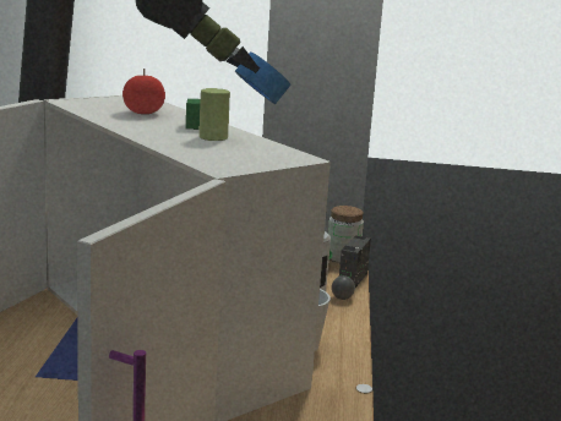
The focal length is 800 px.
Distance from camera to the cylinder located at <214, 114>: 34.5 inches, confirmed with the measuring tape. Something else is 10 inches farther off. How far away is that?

44.5 inches

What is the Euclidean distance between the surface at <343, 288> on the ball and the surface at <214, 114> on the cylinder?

14.6 inches

